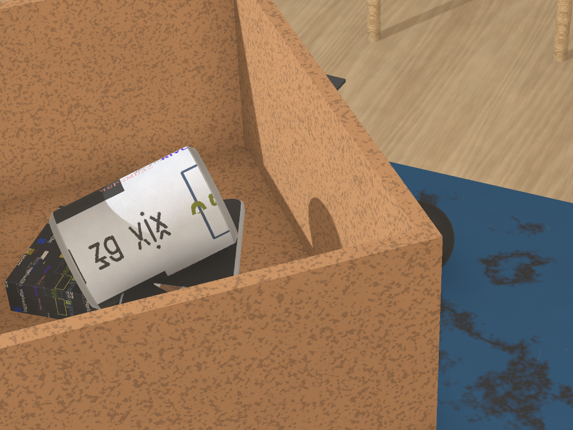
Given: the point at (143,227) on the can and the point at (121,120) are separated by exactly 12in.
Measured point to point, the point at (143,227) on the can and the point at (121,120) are 12in apart.
